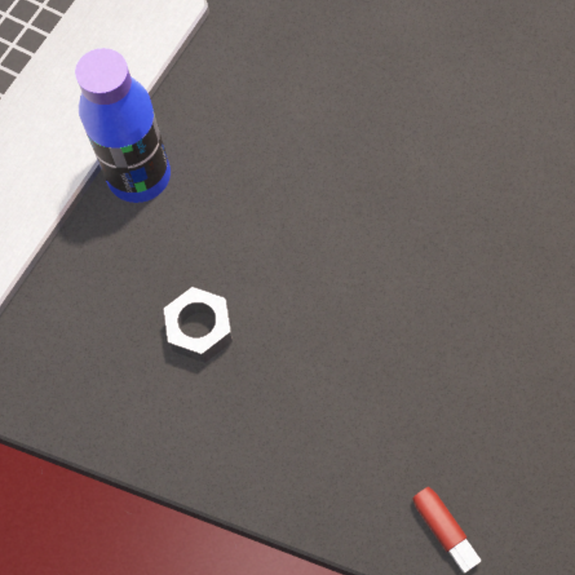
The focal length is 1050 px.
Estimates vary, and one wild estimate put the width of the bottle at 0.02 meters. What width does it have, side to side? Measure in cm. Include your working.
Depth ~ 63.2 cm
Endpoints: (88, 138), (152, 112)
Size in the image = sqrt((152 - 88)**2 + (138 - 112)**2) = 69 px
True size = depth * size in the image / focal length = 63.2 * 69 / 1050 = 4.2 cm
